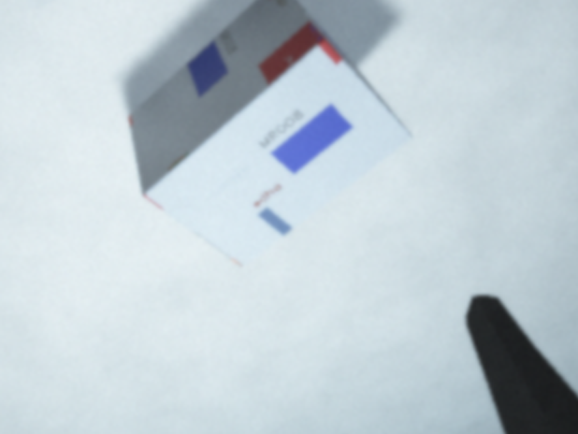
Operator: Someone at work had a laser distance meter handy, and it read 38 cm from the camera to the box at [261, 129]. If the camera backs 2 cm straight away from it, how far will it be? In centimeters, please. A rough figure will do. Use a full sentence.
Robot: That comes to 40 cm.
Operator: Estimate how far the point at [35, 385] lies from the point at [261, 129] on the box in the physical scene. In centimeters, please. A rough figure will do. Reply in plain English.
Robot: Straight-line distance, the point at [261, 129] on the box to the point at [35, 385]: 38 cm.
